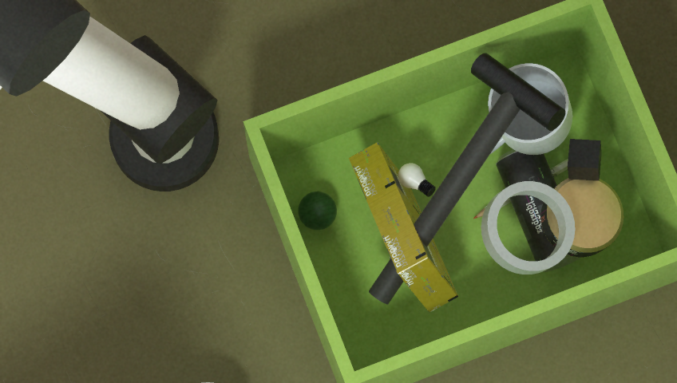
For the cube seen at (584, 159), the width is 0.03 m.
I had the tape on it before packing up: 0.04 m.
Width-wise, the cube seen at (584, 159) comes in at 0.04 m.
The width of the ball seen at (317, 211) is 0.05 m.
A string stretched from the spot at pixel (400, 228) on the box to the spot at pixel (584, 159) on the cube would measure 0.25 m.
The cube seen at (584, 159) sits 3.09 m from the camera.
